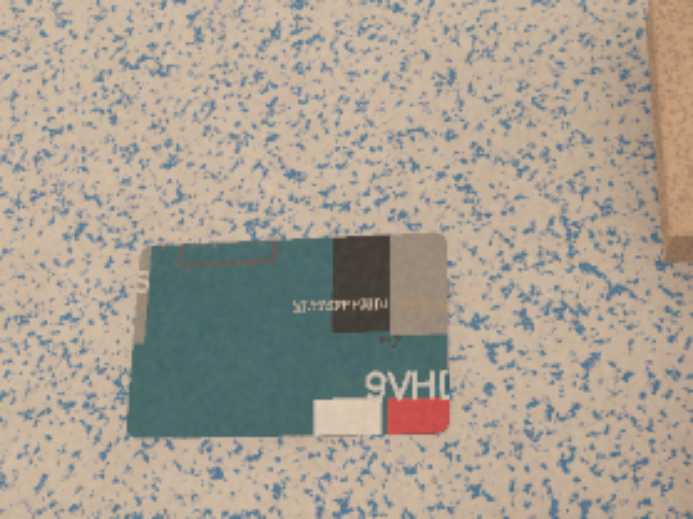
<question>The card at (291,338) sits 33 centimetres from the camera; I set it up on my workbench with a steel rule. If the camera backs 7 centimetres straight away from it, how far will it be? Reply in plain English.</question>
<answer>Going by the figure you gave, it's 40 centimetres.</answer>
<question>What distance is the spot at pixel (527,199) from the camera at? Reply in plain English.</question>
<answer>In camera coordinates, the spot at pixel (527,199) has a depth of 33.1 centimetres.</answer>
